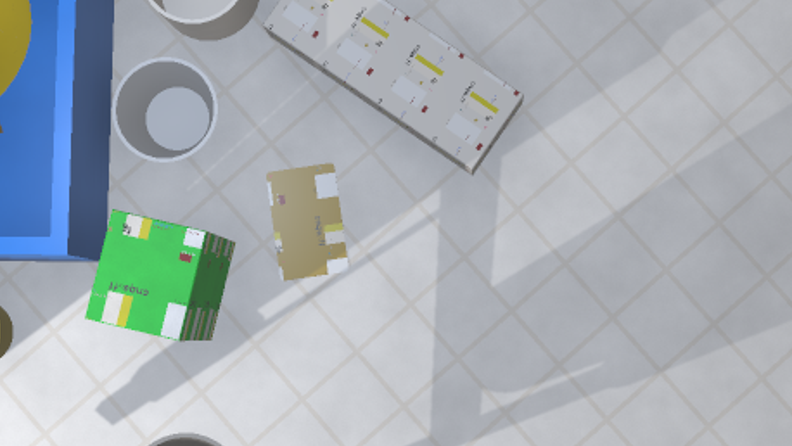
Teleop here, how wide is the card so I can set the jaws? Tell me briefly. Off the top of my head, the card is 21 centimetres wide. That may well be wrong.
Something like 5 centimetres.
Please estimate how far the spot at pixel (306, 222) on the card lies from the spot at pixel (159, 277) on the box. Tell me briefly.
Approximately 22 centimetres.
